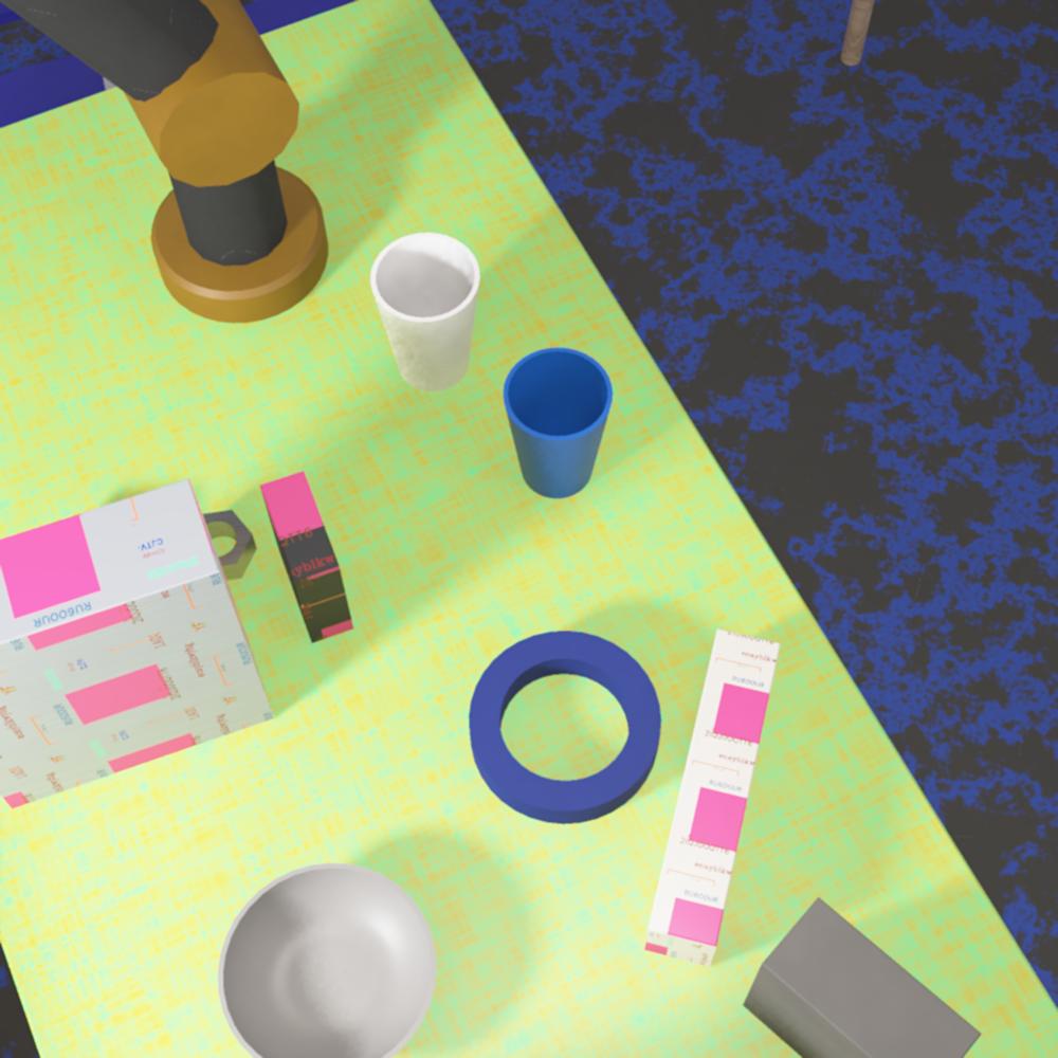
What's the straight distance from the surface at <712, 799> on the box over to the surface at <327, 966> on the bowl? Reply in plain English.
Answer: Between the surface at <712, 799> on the box and the surface at <327, 966> on the bowl, the distance is 0.233 metres.
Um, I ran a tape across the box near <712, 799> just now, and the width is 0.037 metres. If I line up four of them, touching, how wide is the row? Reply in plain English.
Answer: That would be 0.148 metres.
